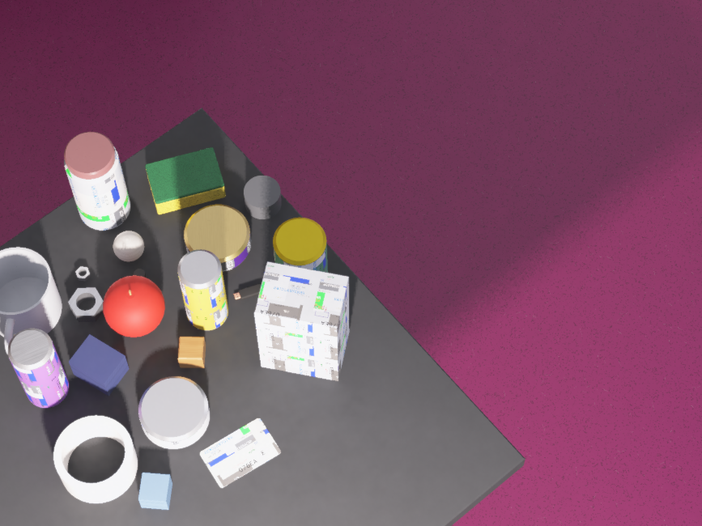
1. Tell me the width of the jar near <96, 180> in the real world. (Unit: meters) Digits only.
0.07
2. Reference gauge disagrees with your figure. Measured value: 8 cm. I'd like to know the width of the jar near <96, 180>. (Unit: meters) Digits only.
0.08
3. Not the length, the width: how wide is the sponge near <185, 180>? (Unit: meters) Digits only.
0.11
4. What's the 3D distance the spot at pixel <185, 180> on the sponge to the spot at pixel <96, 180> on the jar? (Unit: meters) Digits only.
0.18
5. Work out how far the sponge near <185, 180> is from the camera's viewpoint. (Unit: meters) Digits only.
2.7
